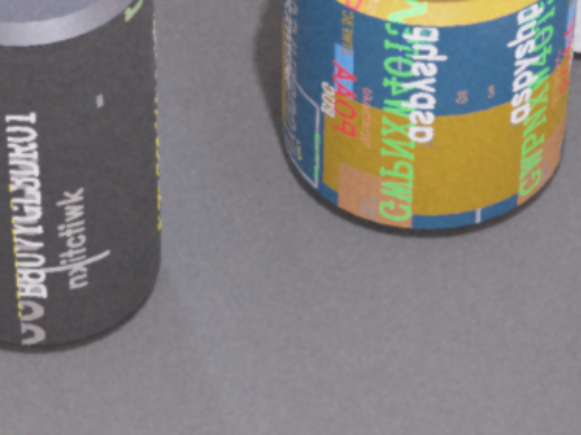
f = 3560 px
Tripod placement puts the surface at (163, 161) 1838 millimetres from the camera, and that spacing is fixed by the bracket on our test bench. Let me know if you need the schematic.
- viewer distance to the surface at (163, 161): 1838 millimetres
